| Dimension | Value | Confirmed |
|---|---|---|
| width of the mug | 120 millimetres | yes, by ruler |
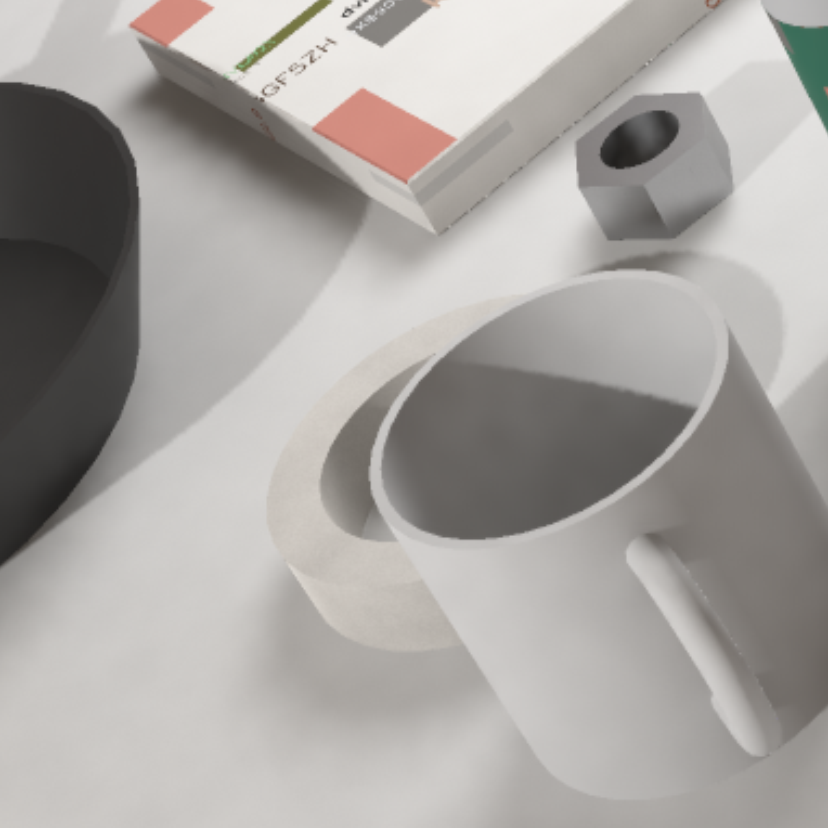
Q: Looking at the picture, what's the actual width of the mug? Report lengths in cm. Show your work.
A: Physical size: about 12.0 cm (your figure)
So the width is 12.0 cm.
